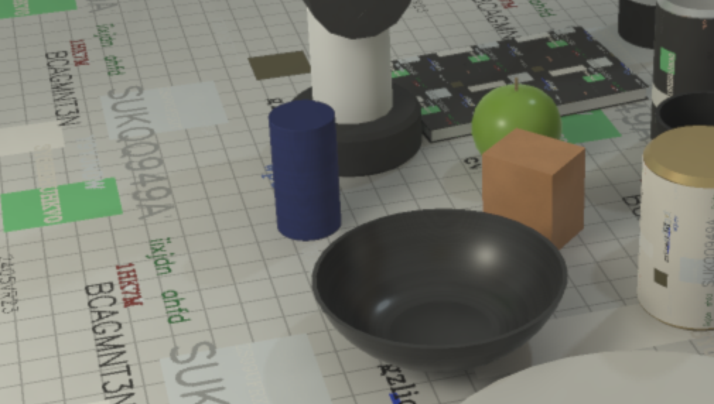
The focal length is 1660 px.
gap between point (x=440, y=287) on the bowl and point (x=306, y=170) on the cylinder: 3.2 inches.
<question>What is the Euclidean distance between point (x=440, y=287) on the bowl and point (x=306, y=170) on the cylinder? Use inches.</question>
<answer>3.2 inches</answer>
